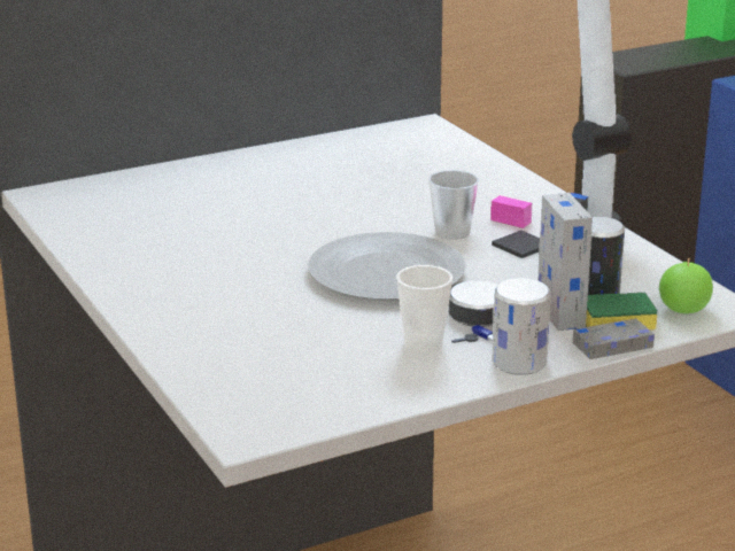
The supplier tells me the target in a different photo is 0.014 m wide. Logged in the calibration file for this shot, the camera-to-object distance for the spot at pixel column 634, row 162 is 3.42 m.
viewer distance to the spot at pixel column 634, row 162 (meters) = 3.42
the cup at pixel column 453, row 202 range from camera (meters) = 2.05
